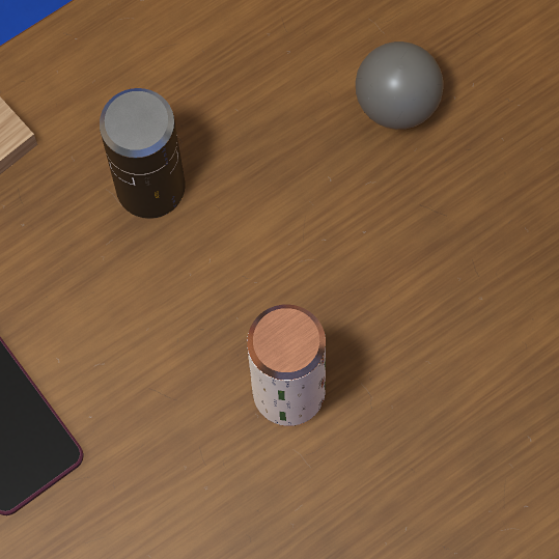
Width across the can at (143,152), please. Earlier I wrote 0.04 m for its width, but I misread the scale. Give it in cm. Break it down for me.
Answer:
Distance ≈ 143.3 cm
Edges: (108, 162), (177, 145)
Apparent size = sqrt((177 - 108)^2 + (162 - 145)^2) = 71 px
Focal length ≈ 2020 px
Actual size = distance * apparent size / focal length = 143.3 * 71 / 2020 = 5.0 cm
